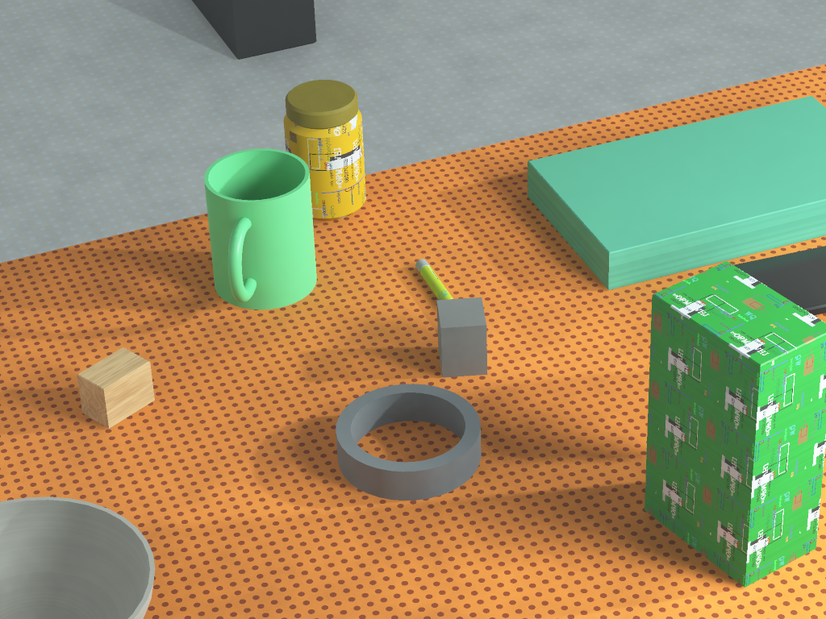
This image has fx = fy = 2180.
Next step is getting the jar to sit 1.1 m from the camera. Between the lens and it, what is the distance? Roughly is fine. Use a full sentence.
The jar is at a depth of 1.7 m.
